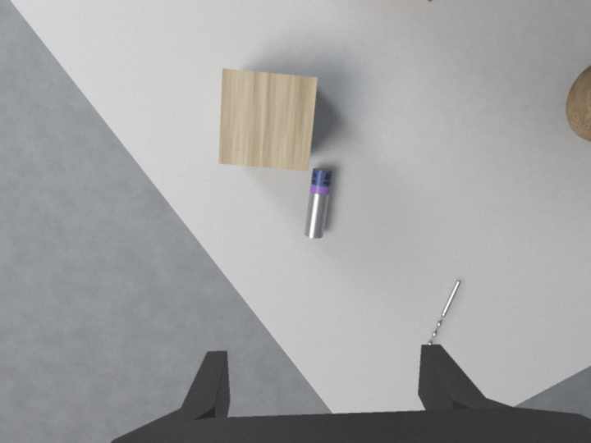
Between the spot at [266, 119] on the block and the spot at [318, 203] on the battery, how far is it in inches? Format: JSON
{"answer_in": 3.1}
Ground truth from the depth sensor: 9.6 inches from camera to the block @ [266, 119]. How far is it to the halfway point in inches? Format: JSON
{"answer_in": 4.8}
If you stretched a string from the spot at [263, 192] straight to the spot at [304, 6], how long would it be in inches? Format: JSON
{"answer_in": 5}
